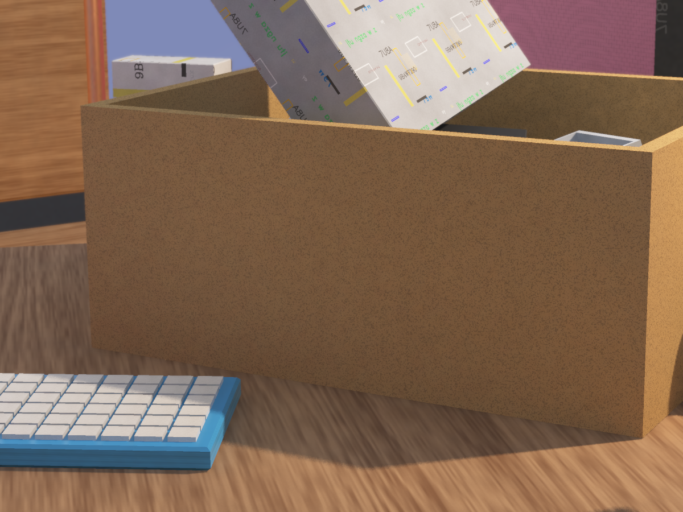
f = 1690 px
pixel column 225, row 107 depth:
127.1 cm
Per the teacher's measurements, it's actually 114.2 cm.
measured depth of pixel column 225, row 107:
114.2 cm
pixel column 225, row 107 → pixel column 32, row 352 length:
21.7 cm
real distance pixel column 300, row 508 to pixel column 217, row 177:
25.2 cm
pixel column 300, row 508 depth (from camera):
80 cm
